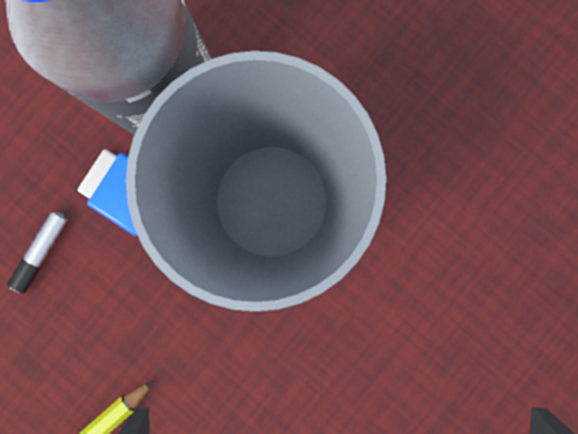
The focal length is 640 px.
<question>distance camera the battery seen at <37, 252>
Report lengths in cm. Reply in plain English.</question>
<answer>Depth: 32.4 centimetres.</answer>
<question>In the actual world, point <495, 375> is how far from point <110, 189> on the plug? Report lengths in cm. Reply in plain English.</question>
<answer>I'd say 21.8 centimetres.</answer>
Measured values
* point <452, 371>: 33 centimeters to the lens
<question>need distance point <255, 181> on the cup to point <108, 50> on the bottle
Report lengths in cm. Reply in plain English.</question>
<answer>Straight line: 14.4 centimetres.</answer>
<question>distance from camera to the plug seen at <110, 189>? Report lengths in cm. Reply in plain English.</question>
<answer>The camera is 33 centimetres from the plug seen at <110, 189>.</answer>
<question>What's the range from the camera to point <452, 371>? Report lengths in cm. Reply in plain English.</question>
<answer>Based on your figure, 33 centimetres.</answer>
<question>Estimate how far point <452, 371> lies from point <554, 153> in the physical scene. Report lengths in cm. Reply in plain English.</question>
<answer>It comes to 12.4 centimetres.</answer>
